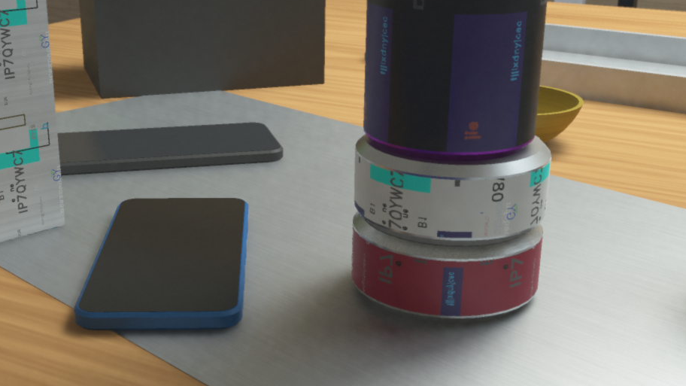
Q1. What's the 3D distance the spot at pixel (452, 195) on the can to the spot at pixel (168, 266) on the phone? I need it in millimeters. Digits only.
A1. 139

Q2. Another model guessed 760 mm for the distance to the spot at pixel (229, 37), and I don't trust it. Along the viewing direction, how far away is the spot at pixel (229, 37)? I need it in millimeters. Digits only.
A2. 815

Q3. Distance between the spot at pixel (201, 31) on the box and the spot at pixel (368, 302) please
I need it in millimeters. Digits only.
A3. 427

